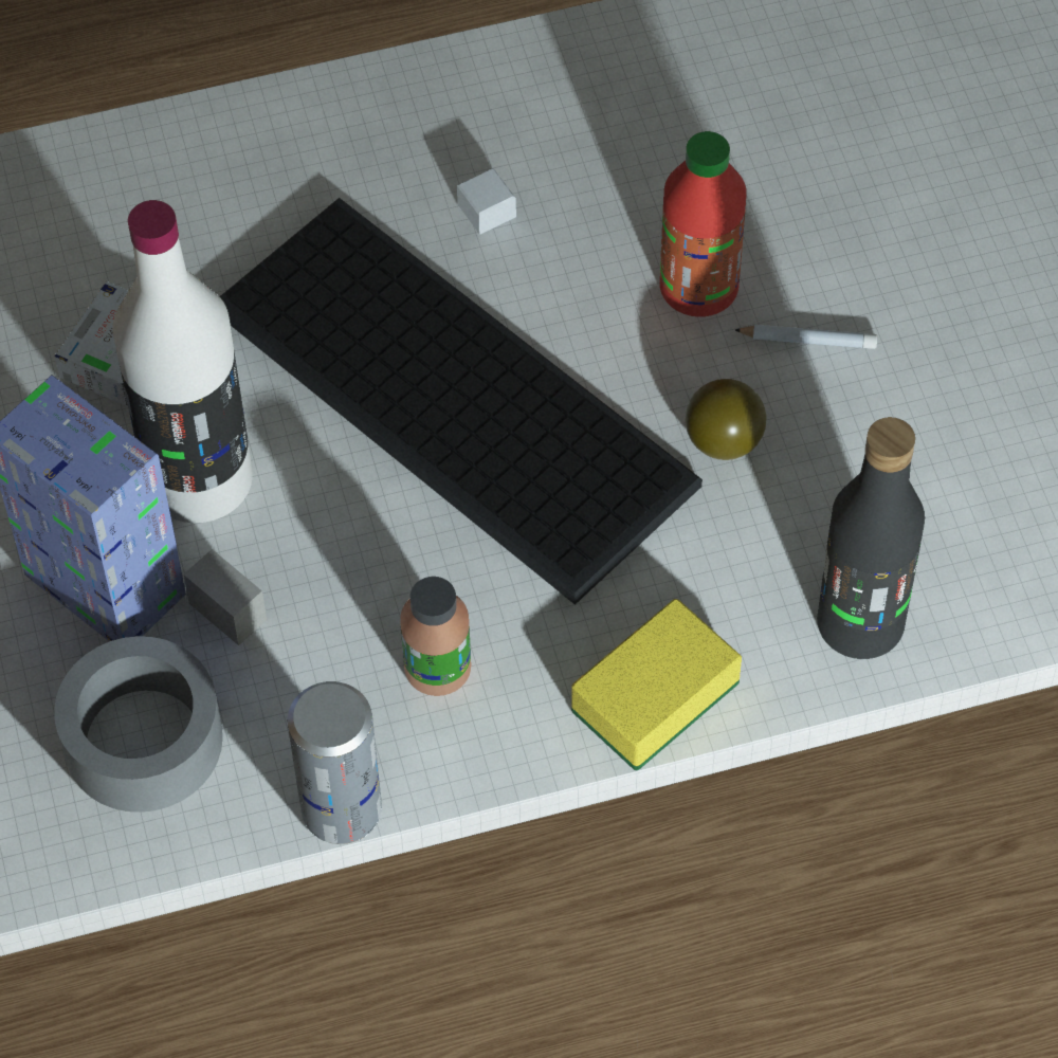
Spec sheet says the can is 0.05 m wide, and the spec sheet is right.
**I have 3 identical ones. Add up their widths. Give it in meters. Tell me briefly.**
That would be 0.15 m.

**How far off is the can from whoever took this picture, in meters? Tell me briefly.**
The distance from the camera to the can is 1.94 m.

